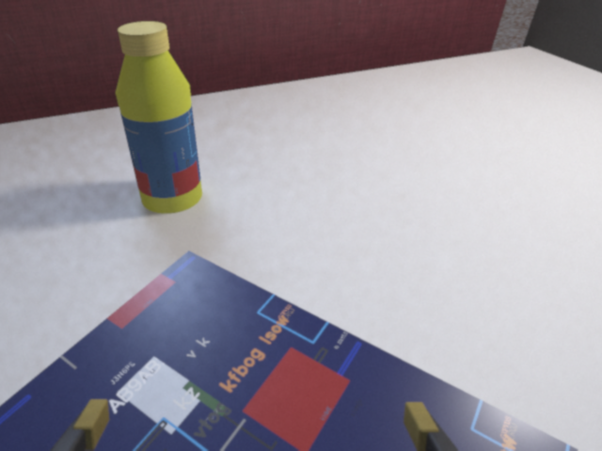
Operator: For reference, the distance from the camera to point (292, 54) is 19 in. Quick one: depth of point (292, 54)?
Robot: 19 in
